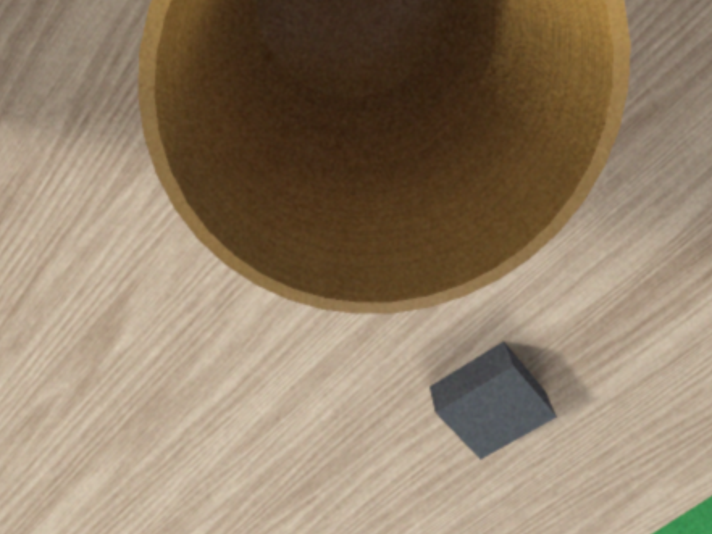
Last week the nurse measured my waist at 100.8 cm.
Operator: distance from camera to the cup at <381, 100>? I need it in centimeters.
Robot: 24.2
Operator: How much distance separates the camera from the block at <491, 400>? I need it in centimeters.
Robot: 29.7
